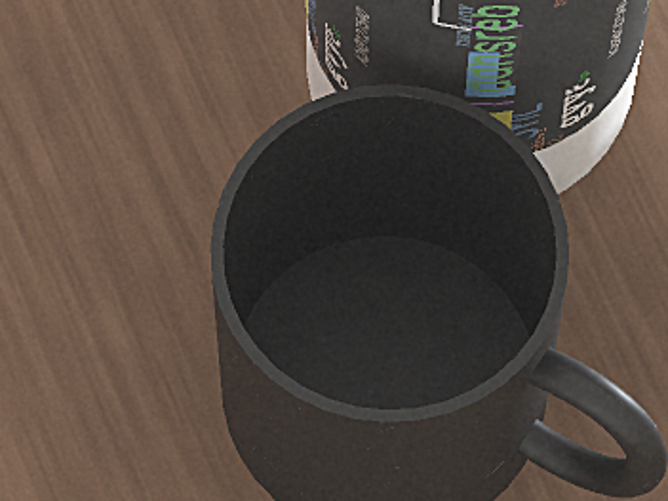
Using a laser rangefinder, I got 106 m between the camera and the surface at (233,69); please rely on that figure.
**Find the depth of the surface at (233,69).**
Roughly 106 centimeters. The 106 m figure must have the wrong number or unit.

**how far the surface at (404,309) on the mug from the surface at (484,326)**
about 2 centimeters

